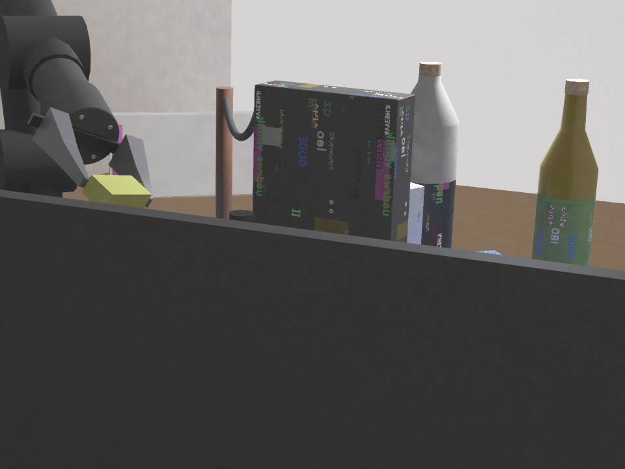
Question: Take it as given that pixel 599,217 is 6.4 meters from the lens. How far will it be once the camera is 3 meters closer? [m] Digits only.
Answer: 3.4

